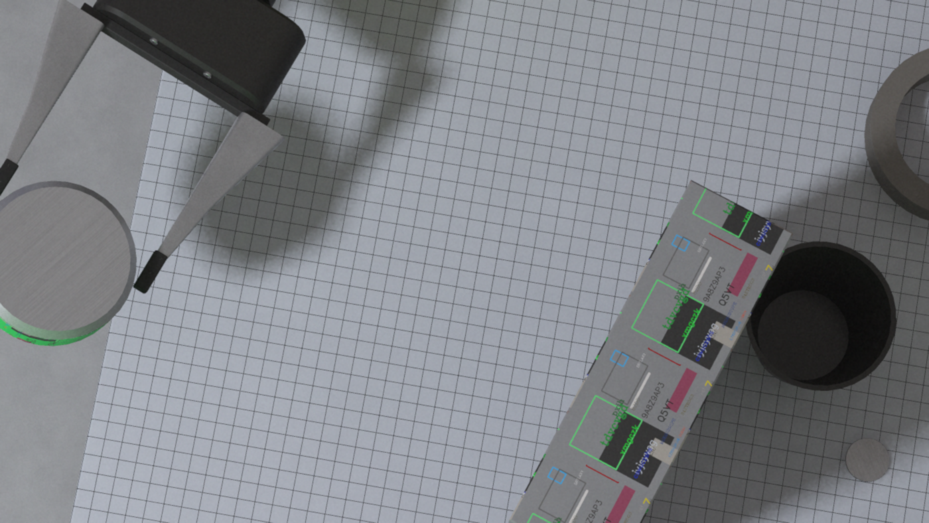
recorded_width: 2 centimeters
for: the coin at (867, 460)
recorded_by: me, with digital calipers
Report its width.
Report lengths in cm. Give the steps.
Actual span ≈ 2.0 cm (given)
There's nothing to calculate: the width is 2.0 cm.
